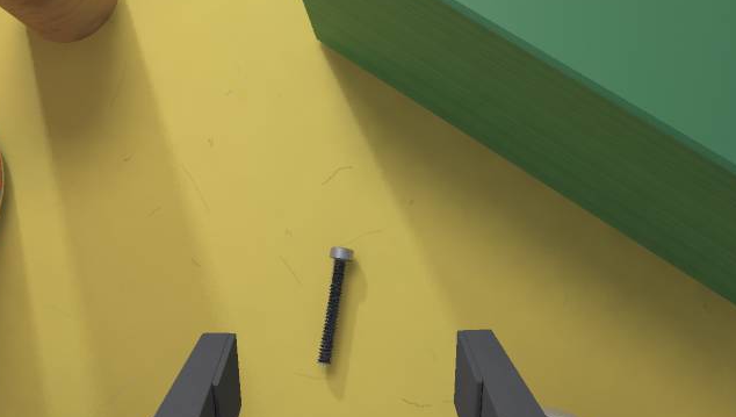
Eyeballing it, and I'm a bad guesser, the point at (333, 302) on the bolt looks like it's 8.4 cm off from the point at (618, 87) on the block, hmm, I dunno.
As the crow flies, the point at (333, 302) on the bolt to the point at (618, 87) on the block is 10.6 cm.
